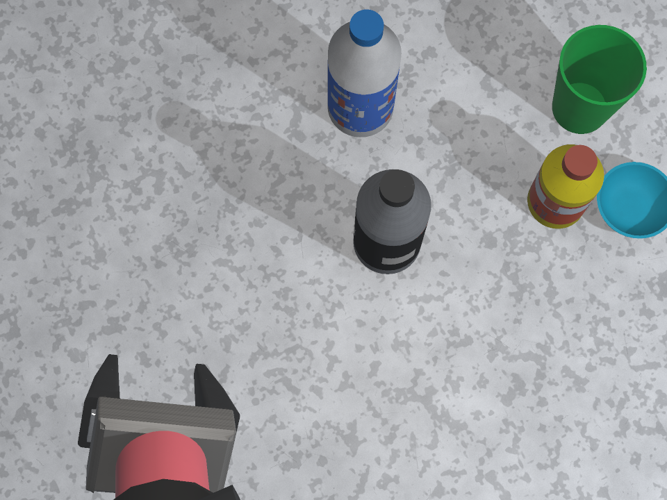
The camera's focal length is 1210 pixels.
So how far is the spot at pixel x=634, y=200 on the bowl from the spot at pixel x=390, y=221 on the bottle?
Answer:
Straight line: 11.6 inches.
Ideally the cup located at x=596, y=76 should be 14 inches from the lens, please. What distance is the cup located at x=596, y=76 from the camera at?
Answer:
48.3 inches from the camera.
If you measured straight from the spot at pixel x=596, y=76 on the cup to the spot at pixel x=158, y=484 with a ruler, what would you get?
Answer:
Just about 28.8 inches.
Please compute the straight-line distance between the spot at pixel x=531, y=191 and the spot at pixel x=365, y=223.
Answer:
I'd say 8 inches.
